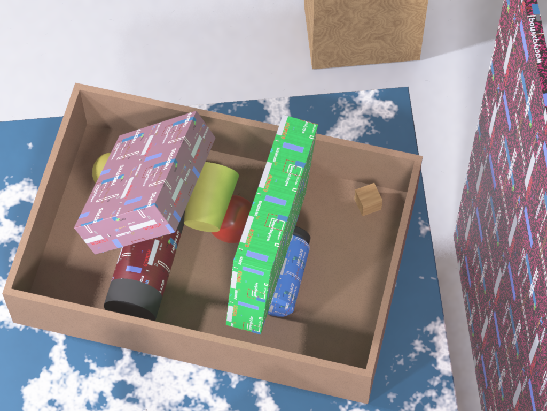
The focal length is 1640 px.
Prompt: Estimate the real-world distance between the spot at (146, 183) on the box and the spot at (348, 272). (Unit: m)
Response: I'd say 0.4 meters.

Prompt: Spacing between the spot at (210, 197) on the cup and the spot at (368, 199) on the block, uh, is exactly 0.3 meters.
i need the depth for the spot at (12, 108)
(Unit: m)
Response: Depth: 3.84 meters.

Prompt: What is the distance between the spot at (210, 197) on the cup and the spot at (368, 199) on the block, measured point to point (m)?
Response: It comes to 0.3 meters.

